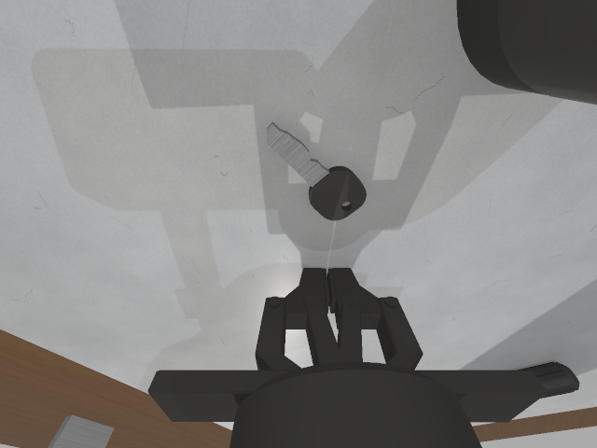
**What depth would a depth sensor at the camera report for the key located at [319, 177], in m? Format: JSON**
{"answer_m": 0.08}

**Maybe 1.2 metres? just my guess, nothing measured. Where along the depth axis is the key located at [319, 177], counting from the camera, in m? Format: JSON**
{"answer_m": 0.08}

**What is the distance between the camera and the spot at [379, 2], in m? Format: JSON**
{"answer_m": 0.06}

